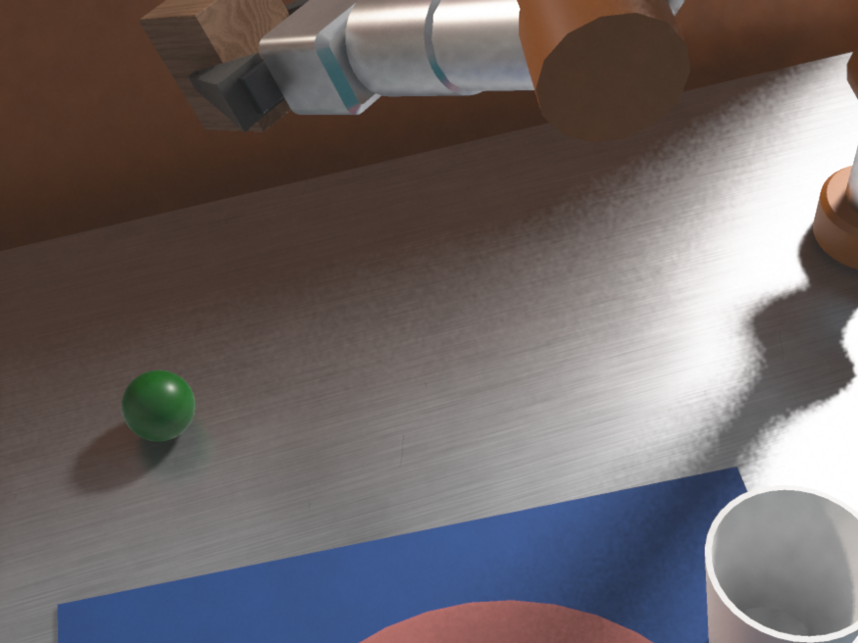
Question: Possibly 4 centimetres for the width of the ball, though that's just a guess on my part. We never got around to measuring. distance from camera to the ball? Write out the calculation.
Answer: Physical span ≈ 4.1 cm
Endpoints: (122, 406), (194, 406)
Apparent span = 194 - 122 = 72 px
Focal length ≈ 1280 px
Depth = focal length × physical span / apparent span = 1280 × 4.1 / 72 = 72.9 cm
